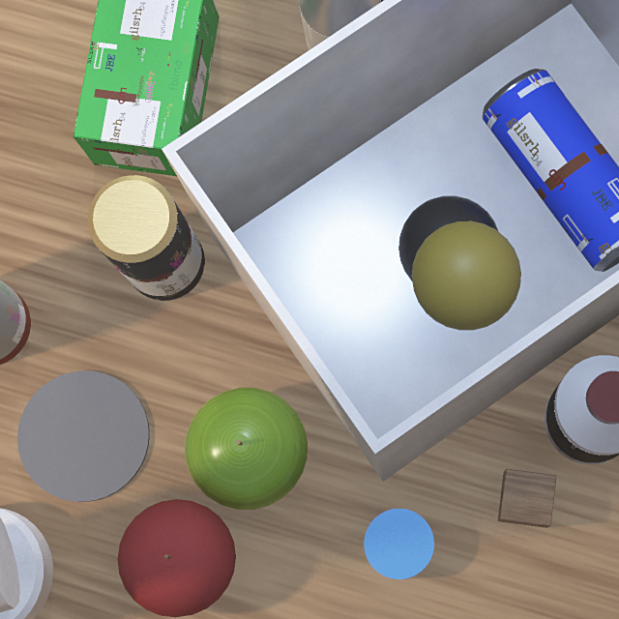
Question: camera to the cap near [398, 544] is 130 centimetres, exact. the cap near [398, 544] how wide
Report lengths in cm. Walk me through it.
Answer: Distance = 130.0 cm (given)
Opposite edges: (364, 544), (433, 544)
Size in pixels = 433 - 364 = 69 px
Focal length: about 1580 px
True size = distance * size in pixels / focal length = 130.0 * 69 / 1580 = 5.7 cm
